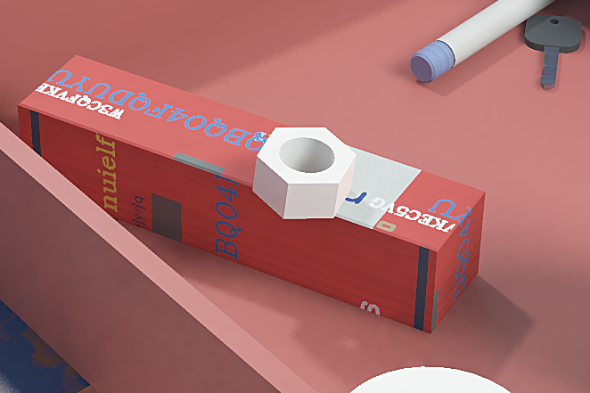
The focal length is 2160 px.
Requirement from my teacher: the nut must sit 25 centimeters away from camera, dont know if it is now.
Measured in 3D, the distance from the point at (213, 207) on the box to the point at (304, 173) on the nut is 5.4 centimeters.
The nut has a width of 3.6 centimeters.
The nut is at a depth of 77.7 centimeters.
